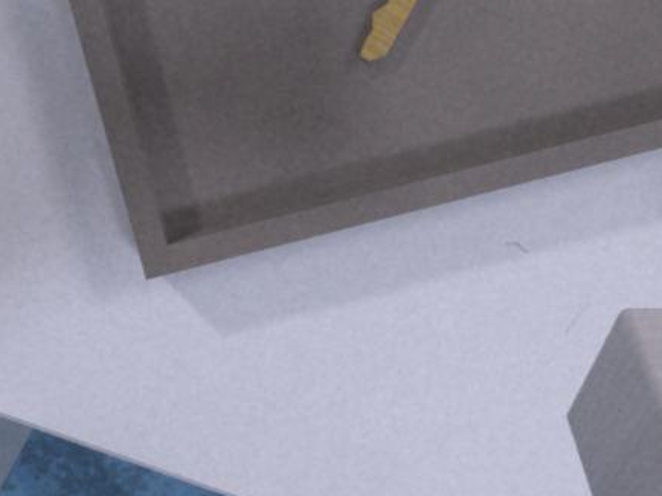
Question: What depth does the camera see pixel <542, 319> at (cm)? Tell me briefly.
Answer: Maybe 20 centimeters.

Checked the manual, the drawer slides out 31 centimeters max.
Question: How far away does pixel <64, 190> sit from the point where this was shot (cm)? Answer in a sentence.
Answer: It's roughly 18 centimeters from the lens.

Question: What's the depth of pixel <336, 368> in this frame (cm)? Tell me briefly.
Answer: Depth: 19 centimeters.

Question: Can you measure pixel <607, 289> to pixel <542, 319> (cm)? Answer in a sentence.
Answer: I get 2 centimeters.

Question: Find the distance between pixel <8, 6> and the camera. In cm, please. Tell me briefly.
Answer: 17 centimeters or so.

